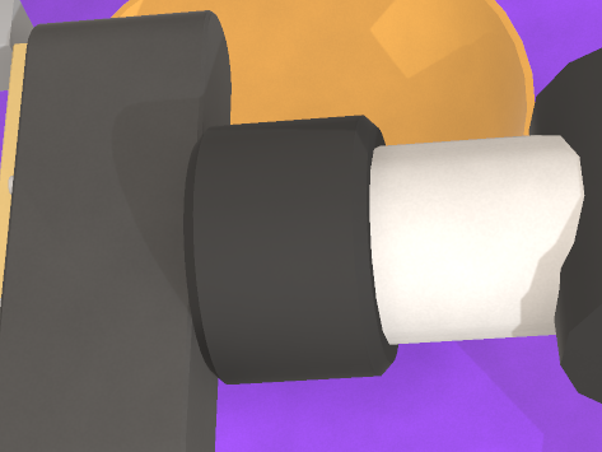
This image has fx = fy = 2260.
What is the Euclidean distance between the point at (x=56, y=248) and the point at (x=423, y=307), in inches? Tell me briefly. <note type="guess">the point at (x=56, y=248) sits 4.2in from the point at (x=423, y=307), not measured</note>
approx 3.5in
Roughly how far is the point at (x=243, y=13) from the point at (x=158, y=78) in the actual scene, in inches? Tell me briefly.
Somewhere around 13.3in.
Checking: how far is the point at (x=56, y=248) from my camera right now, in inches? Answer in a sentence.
Its depth is about 21.4in.
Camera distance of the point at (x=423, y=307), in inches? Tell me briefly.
20.7in, roughly.
